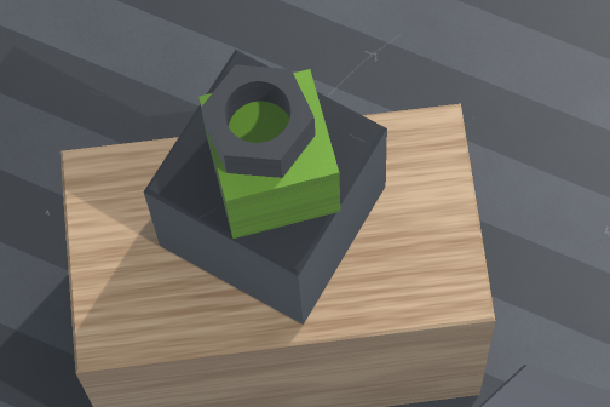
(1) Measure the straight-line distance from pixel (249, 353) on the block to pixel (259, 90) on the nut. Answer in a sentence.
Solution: Measured point to point, pixel (249, 353) on the block and pixel (259, 90) on the nut are 77 millimetres apart.
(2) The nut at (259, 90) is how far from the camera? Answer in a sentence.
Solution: The nut at (259, 90) sits 391 millimetres from the camera.
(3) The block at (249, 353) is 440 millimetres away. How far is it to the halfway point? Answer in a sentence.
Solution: It works out to 220 millimetres.
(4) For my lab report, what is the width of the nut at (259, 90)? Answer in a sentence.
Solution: Width-wise, the nut at (259, 90) comes in at 20 millimetres.
